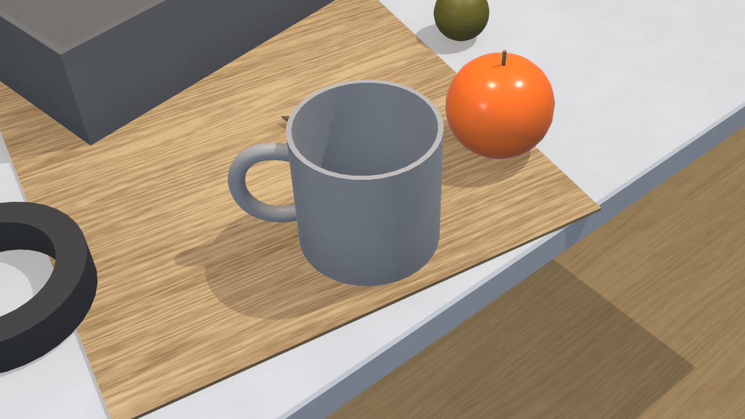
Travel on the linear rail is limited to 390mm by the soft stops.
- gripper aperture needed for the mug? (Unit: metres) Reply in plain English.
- 0.113m wide.
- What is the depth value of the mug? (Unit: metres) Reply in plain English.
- It's 0.461m away.
